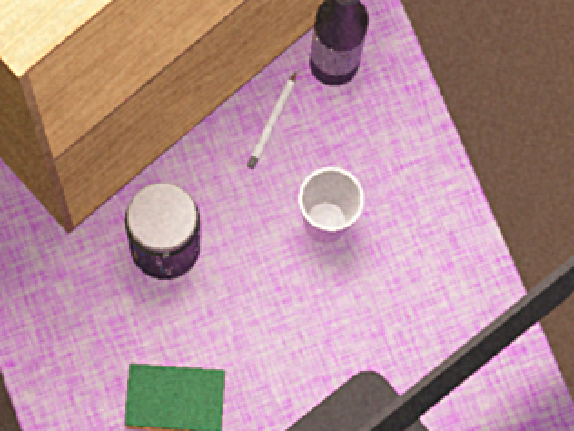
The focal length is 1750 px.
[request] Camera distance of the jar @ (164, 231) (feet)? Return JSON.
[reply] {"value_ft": 6.2}
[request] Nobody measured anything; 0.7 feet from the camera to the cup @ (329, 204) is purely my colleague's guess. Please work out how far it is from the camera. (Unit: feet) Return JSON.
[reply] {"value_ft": 6.7}
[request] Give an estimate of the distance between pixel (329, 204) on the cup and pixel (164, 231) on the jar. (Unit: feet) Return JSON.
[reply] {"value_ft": 0.8}
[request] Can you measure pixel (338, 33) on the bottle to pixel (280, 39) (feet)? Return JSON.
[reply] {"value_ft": 0.5}
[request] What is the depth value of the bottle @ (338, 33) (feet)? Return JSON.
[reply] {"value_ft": 6.4}
